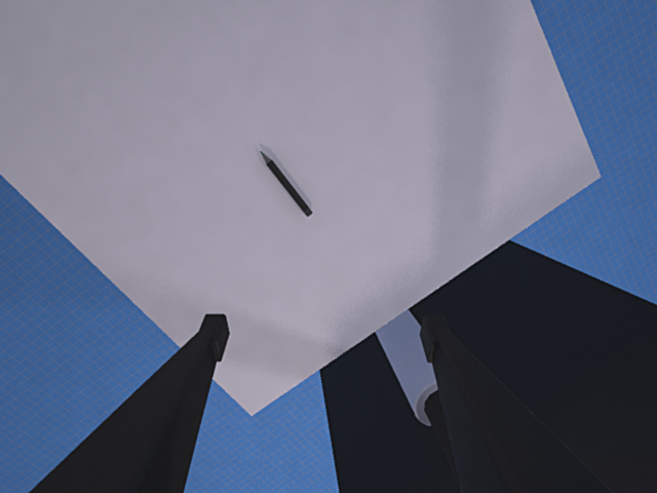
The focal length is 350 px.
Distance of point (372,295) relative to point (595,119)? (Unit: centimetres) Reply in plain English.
Straight line: 129.1 centimetres.

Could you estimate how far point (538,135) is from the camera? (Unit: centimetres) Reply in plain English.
Point (538,135) sits about 45.7 centimetres away.

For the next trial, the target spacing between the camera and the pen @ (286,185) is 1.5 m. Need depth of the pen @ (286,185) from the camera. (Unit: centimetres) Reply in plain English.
Depth: 42.6 centimetres.

